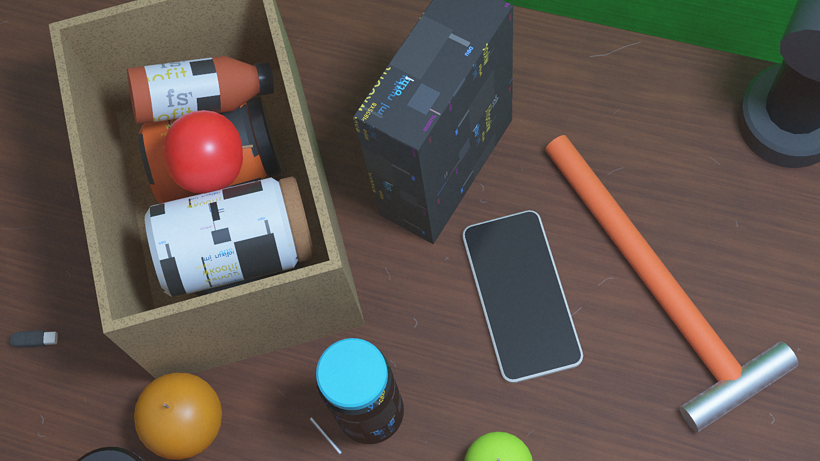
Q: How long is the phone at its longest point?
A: It's 15.8 centimetres long.
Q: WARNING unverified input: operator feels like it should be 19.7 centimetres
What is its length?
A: Roughly 15.8 centimetres.
